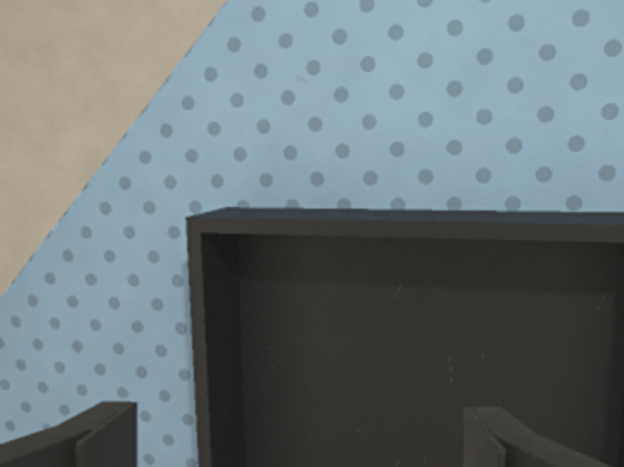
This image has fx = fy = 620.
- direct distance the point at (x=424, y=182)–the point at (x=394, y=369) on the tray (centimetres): 9.4
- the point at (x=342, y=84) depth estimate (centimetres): 29.6
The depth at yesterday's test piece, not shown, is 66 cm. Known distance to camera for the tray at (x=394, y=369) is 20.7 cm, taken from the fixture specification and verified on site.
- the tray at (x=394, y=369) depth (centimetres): 20.7
